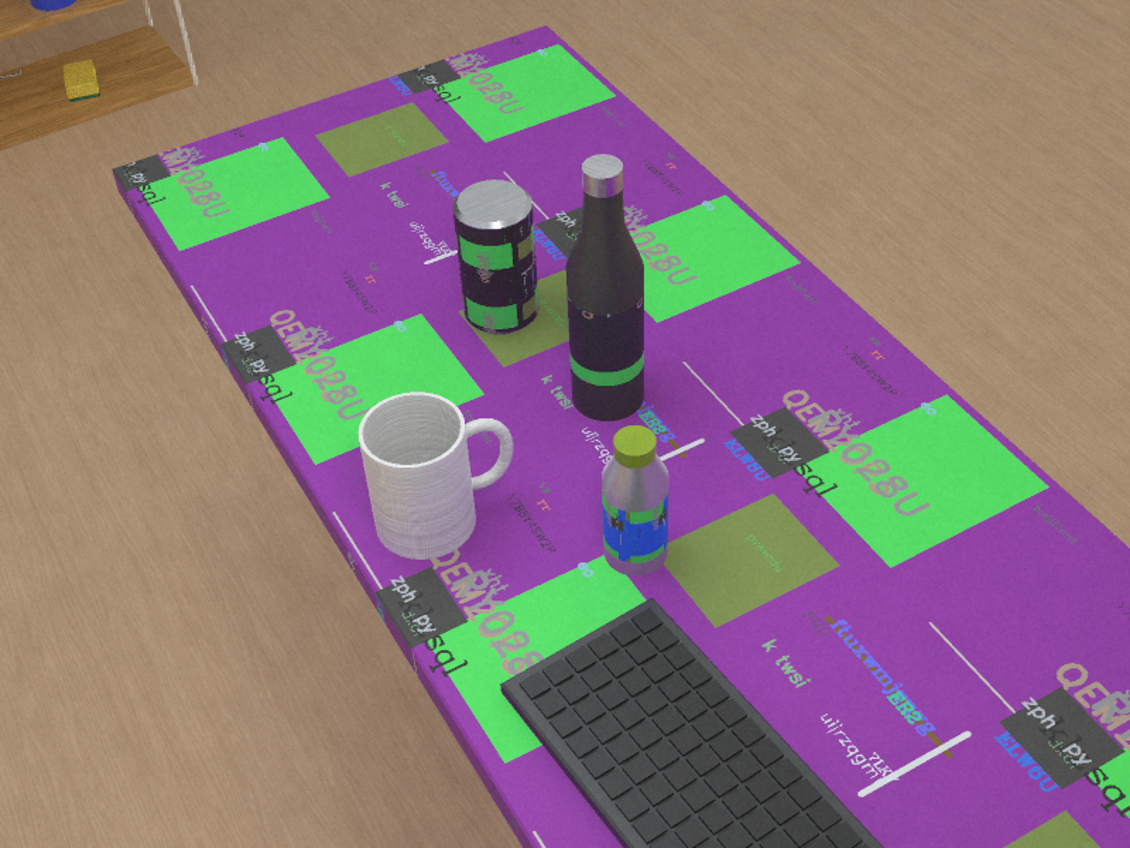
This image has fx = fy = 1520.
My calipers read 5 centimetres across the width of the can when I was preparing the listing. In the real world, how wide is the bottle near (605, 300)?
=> 4.6 centimetres
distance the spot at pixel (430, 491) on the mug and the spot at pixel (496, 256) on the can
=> 20 centimetres
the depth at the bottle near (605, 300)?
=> 92.1 centimetres
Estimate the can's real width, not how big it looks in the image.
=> 5 centimetres
